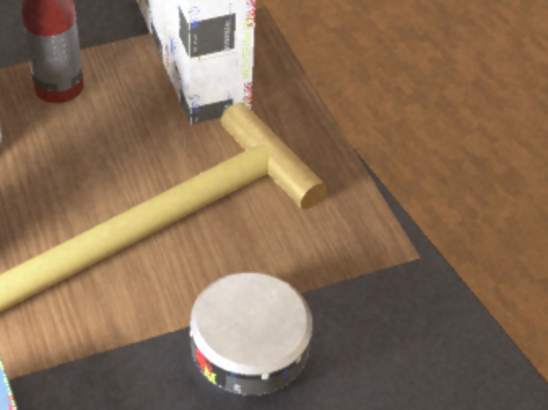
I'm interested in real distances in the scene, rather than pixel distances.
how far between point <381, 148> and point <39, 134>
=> Approximately 1071 millimetres
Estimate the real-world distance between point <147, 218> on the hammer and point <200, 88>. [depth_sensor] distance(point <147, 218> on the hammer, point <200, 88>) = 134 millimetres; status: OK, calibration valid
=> 134 millimetres
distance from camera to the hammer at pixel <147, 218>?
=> Approximately 810 millimetres
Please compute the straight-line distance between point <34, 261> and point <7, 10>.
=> Approximately 330 millimetres
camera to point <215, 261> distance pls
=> Approximately 817 millimetres
